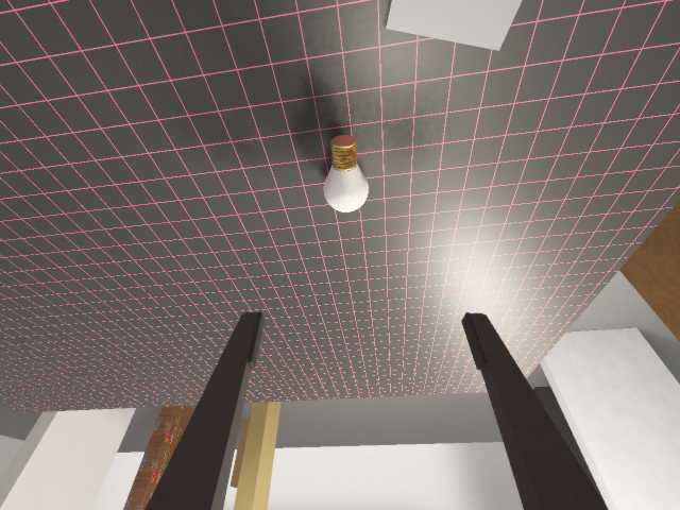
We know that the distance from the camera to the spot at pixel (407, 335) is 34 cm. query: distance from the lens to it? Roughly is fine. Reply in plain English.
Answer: Depth: 34 cm.
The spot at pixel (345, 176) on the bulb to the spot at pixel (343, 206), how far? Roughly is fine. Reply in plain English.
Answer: 2 cm
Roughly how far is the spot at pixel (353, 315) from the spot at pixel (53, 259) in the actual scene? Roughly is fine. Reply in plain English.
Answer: Straight line: 27 cm.
